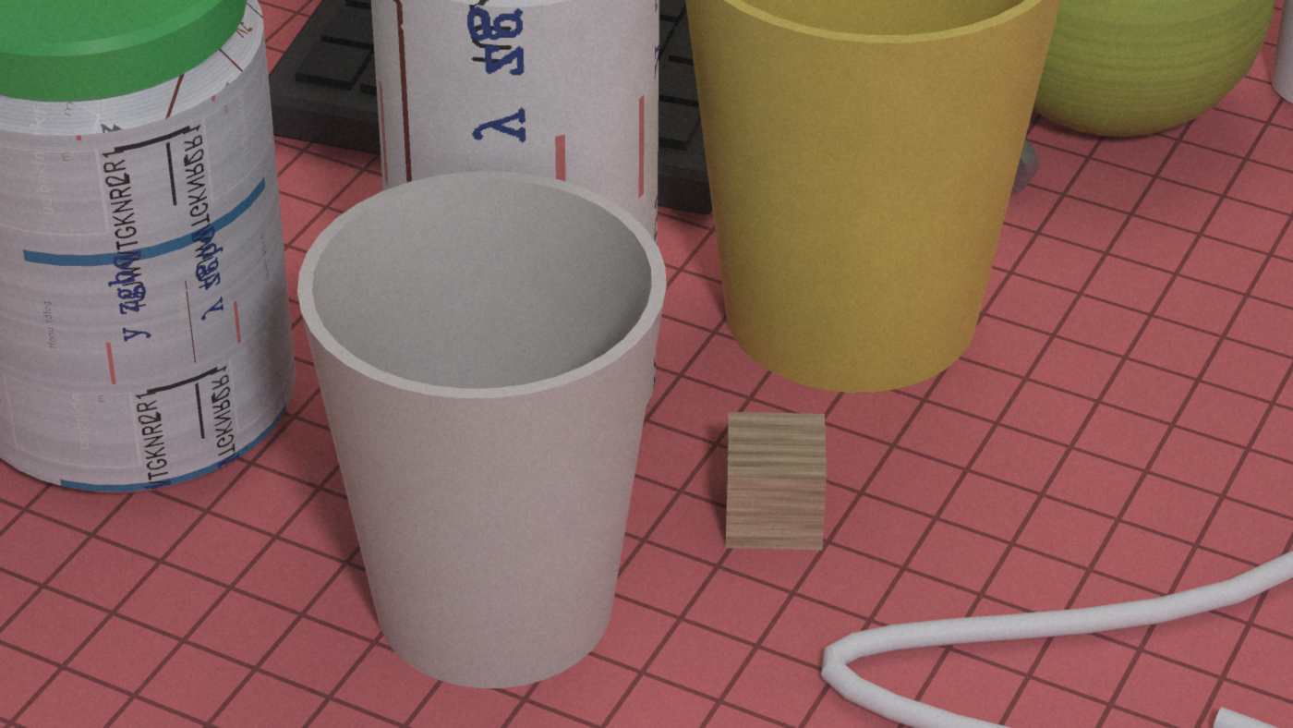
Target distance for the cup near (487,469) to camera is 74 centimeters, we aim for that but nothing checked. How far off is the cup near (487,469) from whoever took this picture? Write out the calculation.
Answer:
Actual size: about 11.1 cm
Opposite edges: (454, 173), (576, 663)
Size in pixels = sqrt((576 - 454)^2 + (663 - 173)^2) = 505 px
Focal length: about 2960 px
Distance from the camera = focal length * actual size / size in pixels = 2960 * 11.1 / 505 = 65.1 cm
